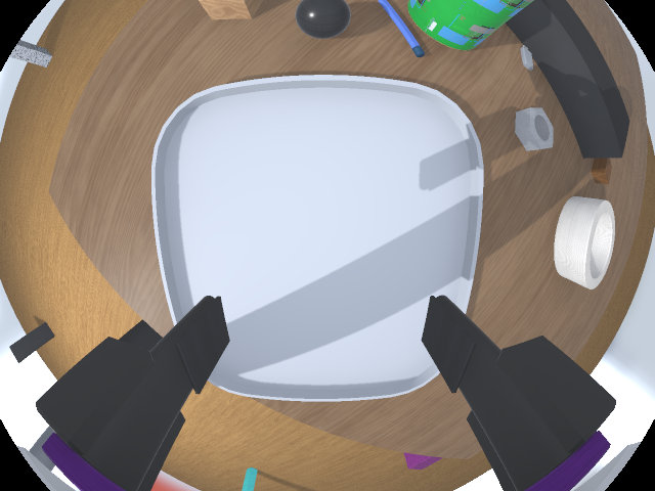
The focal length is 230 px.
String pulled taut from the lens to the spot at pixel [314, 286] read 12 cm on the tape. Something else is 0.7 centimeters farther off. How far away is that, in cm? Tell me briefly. That comes to 12.7 centimeters.
